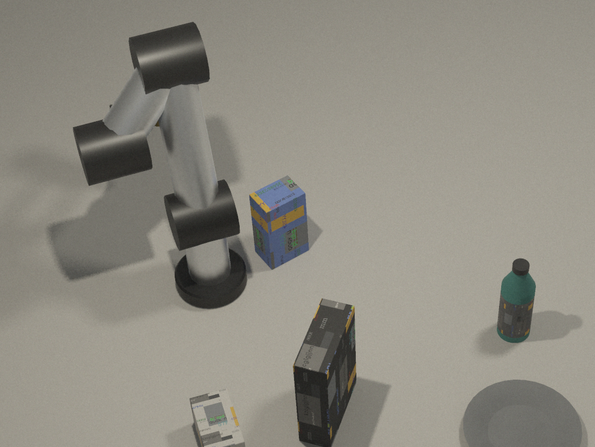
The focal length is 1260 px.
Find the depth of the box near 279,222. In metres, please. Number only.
2.42
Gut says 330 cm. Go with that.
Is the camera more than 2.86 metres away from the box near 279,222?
No.
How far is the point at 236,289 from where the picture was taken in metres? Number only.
2.43
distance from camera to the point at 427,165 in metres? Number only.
2.69
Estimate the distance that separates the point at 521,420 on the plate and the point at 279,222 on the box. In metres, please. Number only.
0.59
